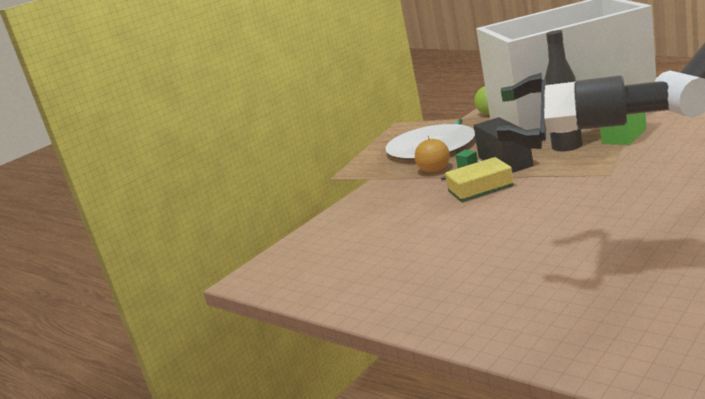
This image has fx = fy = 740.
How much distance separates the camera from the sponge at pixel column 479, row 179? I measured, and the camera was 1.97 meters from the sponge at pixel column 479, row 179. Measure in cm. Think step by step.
Depth ≈ 197.0 cm (as stated)
So the depth is 197.0 cm.
